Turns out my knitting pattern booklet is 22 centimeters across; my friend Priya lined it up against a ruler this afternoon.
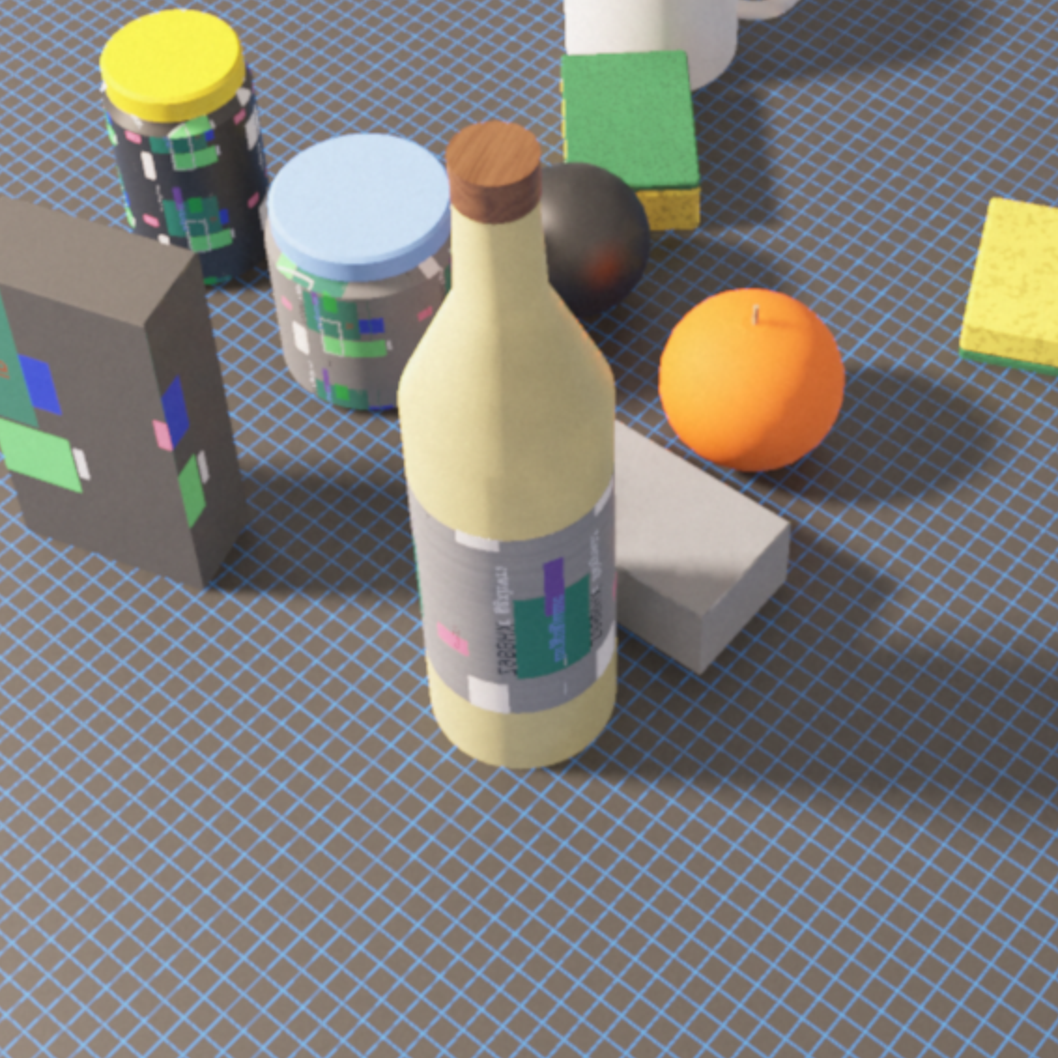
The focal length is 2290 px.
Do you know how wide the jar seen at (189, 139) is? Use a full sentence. The width across the jar seen at (189, 139) works out to 6.6 centimeters.
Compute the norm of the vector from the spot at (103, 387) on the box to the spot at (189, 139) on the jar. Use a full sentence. From the spot at (103, 387) on the box to the spot at (189, 139) on the jar it is 17 centimeters.
